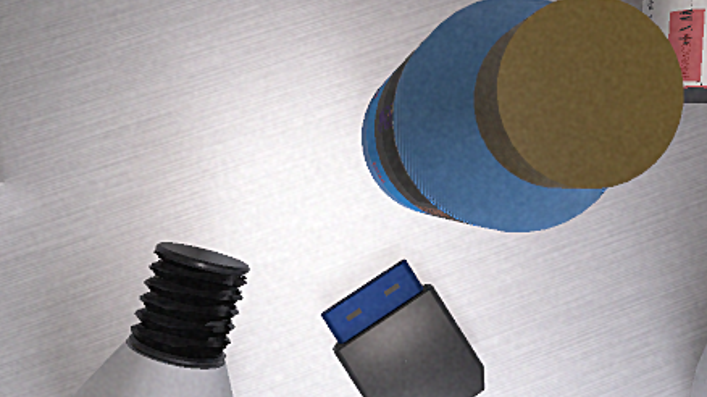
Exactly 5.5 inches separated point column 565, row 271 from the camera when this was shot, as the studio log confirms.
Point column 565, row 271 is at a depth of 5.5 inches.
